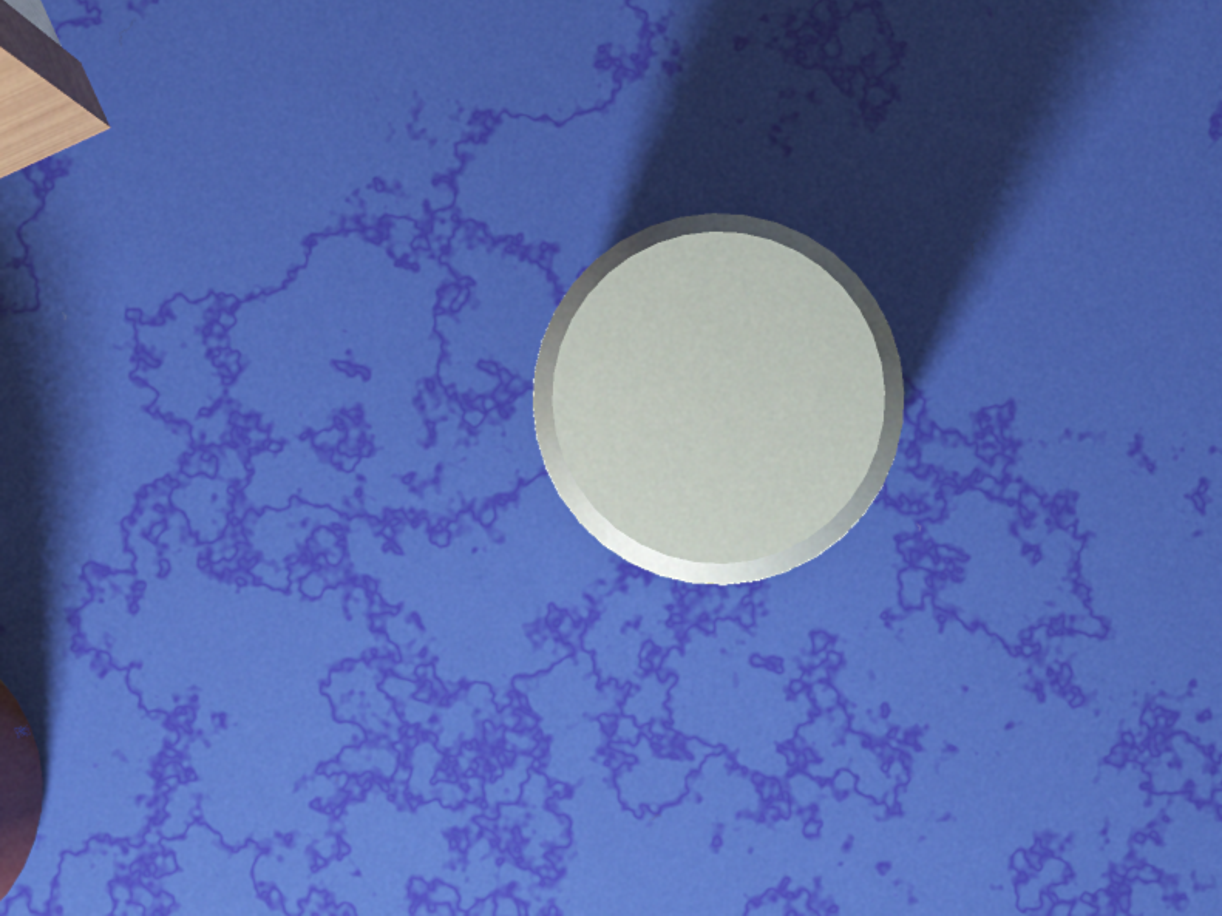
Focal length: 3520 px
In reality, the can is 7.3 centimeters wide.
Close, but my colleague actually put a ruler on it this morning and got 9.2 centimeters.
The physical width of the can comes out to 9.2 centimeters.
